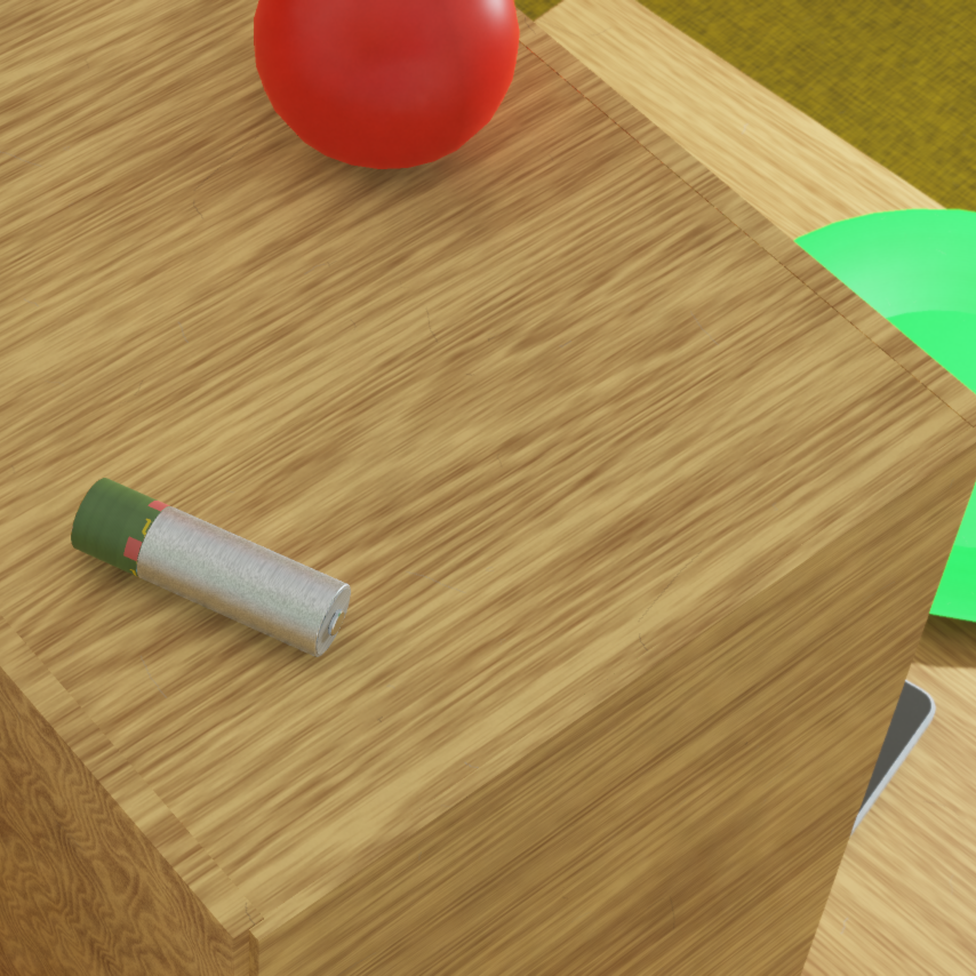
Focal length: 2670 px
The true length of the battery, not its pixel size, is 2.7 in.
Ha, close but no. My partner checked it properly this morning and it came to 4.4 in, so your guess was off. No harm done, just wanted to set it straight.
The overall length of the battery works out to 4.4 in.
